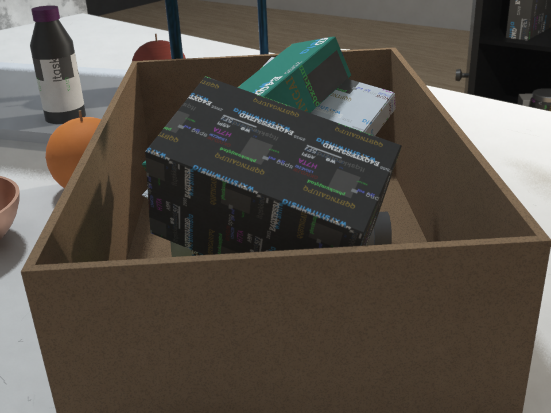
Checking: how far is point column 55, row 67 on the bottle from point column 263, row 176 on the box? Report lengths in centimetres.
roughly 52.7 cm
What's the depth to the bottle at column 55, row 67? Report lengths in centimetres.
roughly 79.3 cm
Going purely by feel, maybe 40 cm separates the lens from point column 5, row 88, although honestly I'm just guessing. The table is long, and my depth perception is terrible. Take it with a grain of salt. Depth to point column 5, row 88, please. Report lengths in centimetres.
roughly 96.6 cm
